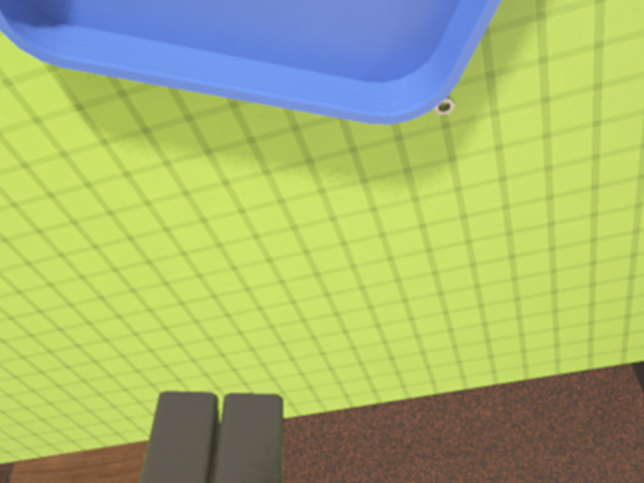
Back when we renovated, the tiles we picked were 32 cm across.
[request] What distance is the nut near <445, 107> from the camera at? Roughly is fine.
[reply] 35 cm.
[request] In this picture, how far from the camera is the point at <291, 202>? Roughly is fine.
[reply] 40 cm.
